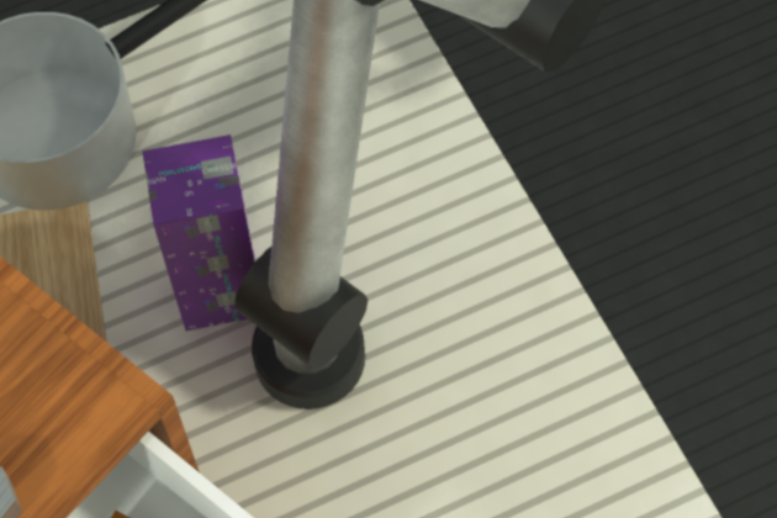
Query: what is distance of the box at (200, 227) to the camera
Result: 1.39 m
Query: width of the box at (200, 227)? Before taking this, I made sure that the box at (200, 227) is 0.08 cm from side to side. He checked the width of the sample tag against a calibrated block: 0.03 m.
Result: It looks closer to 0.08 m, so I'd double-check that 0.08 cm.
